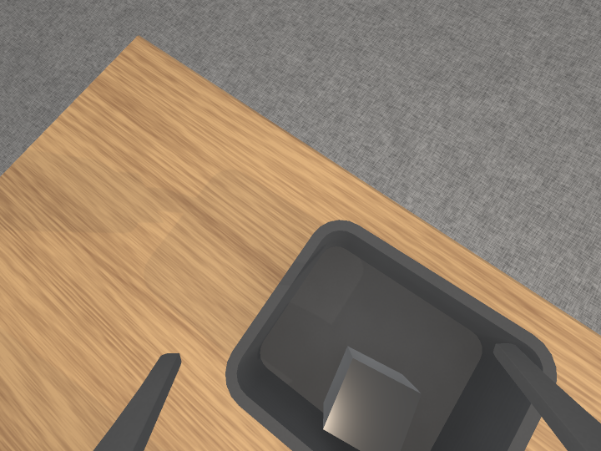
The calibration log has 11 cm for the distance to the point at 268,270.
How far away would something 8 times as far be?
88 cm
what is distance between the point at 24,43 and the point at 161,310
around 111 cm
